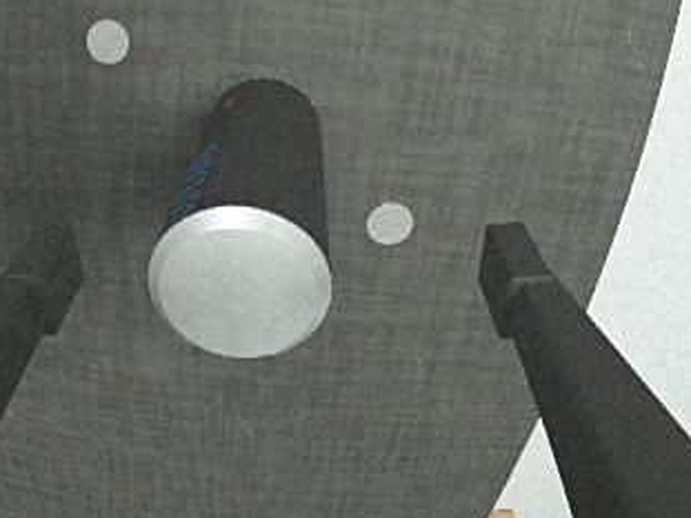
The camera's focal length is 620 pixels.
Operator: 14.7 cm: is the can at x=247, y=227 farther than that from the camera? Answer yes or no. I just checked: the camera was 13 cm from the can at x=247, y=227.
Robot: No
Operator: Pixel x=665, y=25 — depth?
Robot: 21.6 cm
